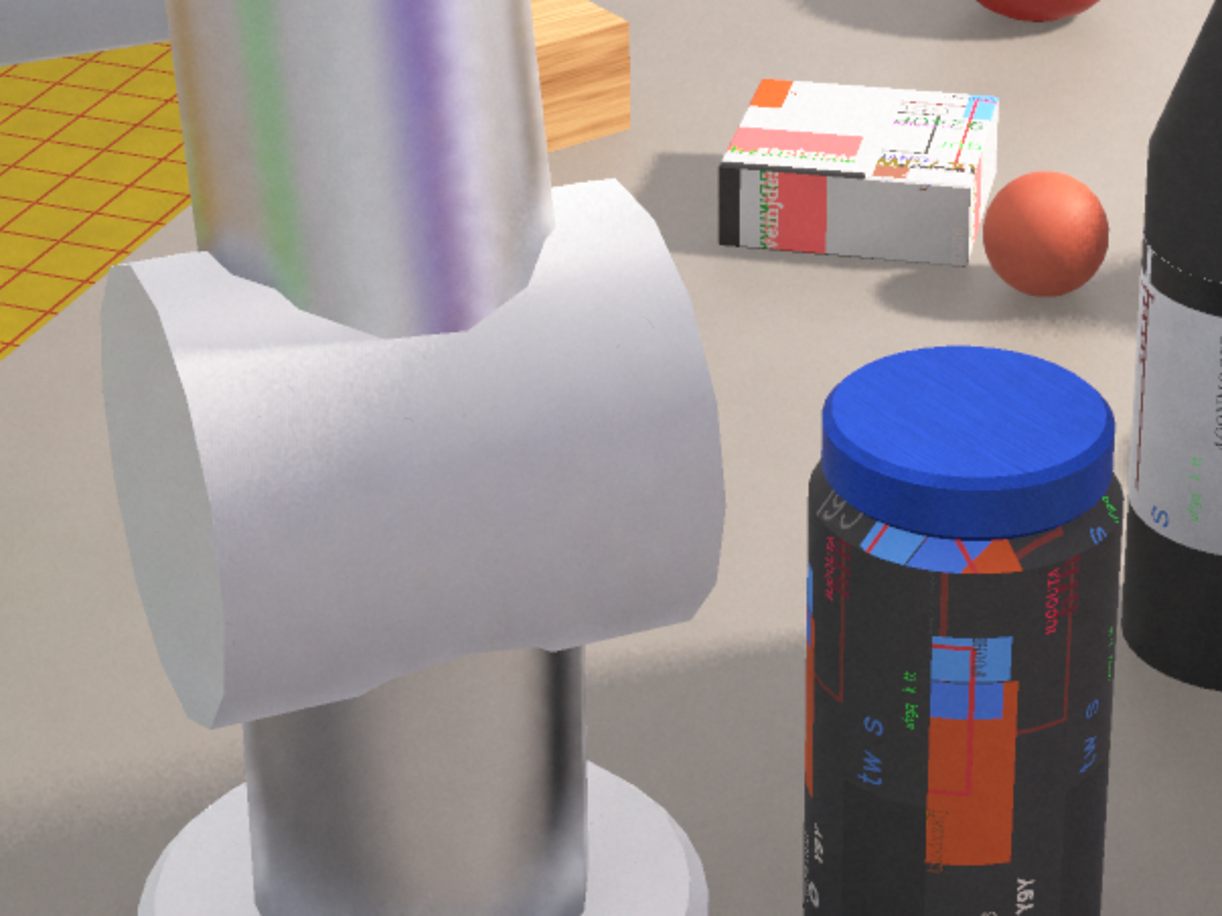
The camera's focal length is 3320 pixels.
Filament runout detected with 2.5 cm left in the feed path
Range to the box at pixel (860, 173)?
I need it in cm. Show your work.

Physical span: about 8.8 cm
Edges: (725, 159), (991, 183)
Apparent span = sqrt((991 - 725)^2 + (183 - 159)^2) = 267 px
Distance from the camera = focal length * physical span / apparent span = 3320 * 8.8 / 267 = 109.4 cm
